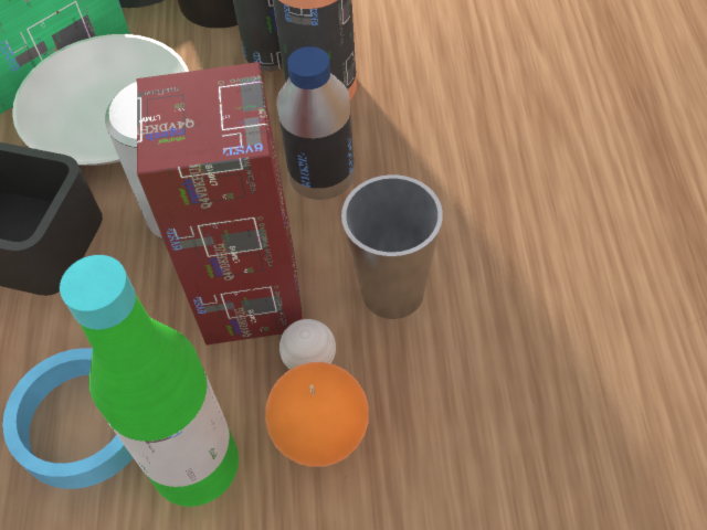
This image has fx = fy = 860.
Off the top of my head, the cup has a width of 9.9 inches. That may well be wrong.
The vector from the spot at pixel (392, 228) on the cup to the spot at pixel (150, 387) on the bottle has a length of 9.6 inches.
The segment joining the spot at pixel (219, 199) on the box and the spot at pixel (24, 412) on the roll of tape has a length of 9 inches.
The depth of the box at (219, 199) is 19.4 inches.
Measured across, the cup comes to 2.3 inches.
